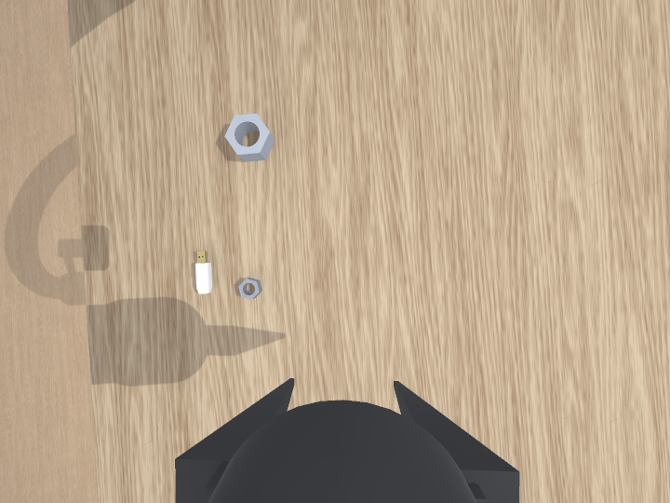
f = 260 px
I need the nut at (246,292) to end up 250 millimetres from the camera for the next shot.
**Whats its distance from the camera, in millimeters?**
Roughly 268 mm.

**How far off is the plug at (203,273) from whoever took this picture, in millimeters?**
I'd say 264 mm.

